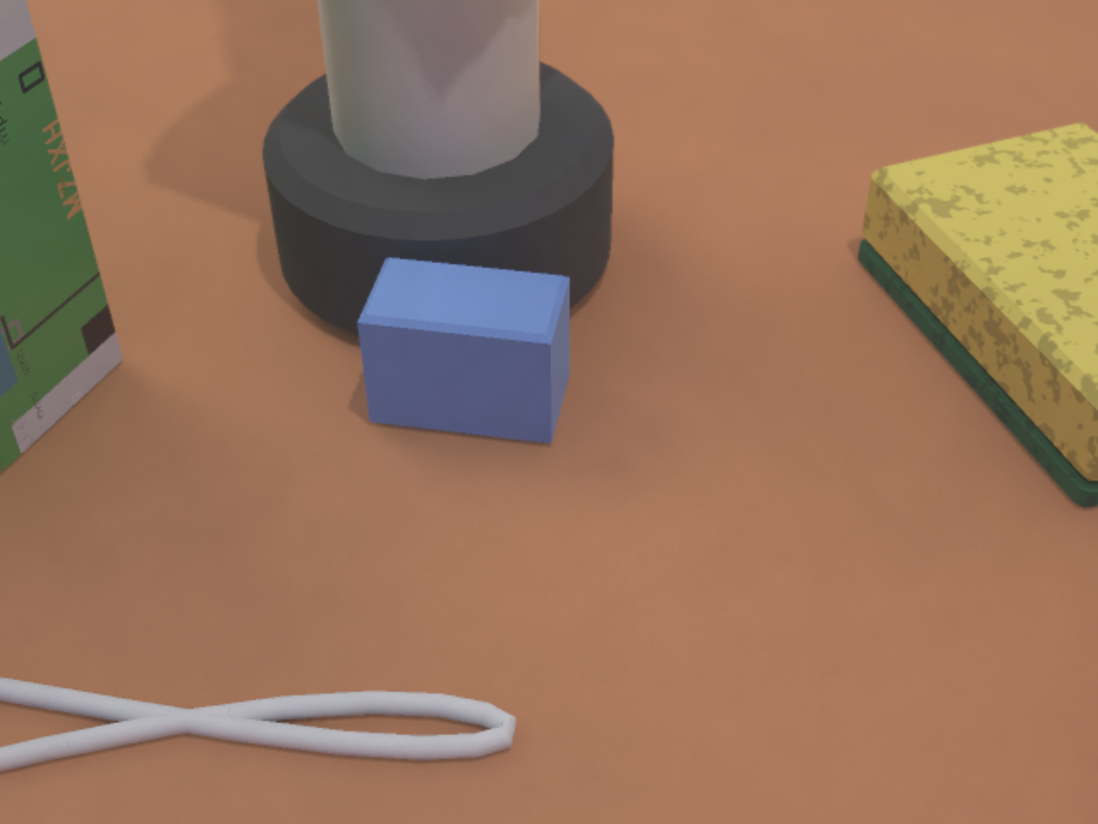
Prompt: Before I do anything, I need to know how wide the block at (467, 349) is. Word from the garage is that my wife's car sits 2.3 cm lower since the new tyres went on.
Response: Roughly 4.1 cm.

